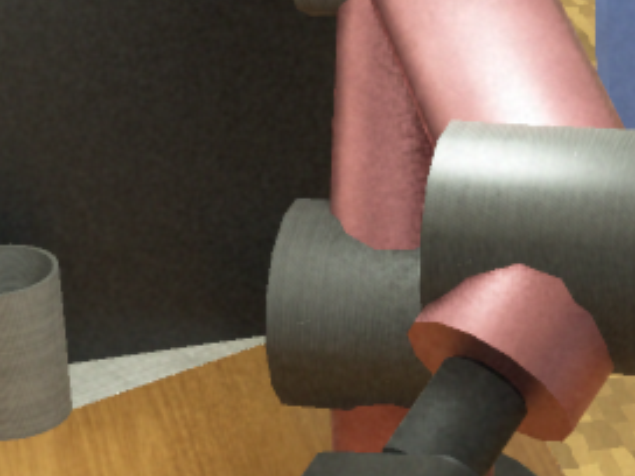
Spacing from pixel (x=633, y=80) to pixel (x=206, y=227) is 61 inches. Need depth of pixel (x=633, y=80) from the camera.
116 inches.
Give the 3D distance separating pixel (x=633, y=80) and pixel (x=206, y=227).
61 inches.
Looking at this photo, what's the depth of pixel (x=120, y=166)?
56.4 inches.
